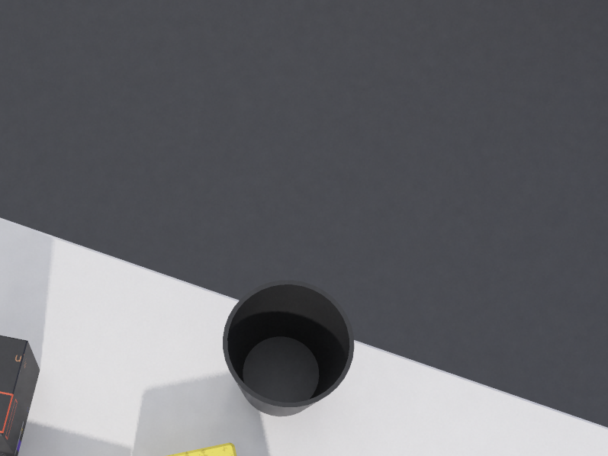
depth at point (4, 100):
1.726 m.
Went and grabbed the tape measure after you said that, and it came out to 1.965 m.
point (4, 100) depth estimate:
1.965 m.
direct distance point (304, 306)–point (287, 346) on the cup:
0.061 m.
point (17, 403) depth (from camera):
0.952 m.
